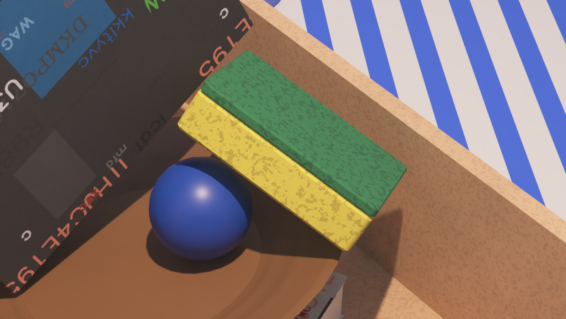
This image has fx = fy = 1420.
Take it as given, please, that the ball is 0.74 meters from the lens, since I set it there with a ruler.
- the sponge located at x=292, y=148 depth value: 0.72 meters
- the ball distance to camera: 0.74 meters
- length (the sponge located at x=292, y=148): 0.11 meters
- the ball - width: 0.06 meters
